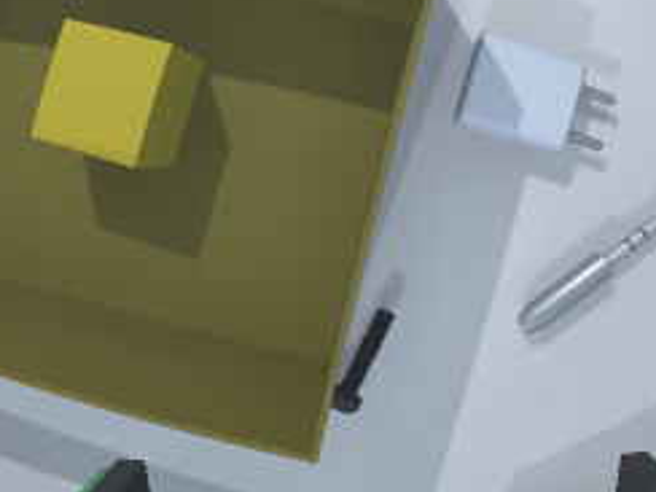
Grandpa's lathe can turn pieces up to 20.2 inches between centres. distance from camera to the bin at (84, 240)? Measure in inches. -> 9.7 inches
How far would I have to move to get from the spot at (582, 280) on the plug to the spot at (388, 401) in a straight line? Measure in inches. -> 3.6 inches
